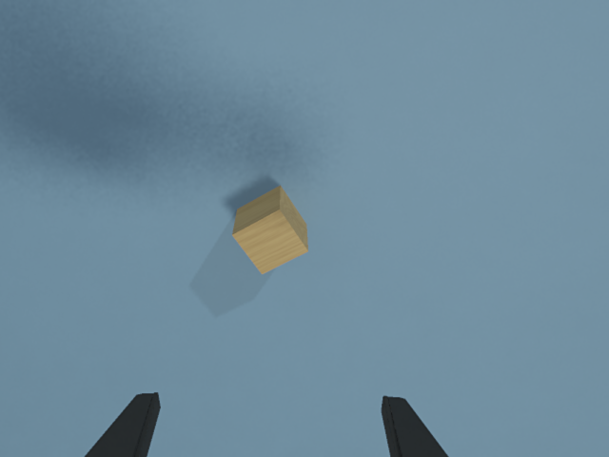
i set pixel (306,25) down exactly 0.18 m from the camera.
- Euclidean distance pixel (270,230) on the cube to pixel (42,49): 0.109 m.
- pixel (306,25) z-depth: 0.18 m.
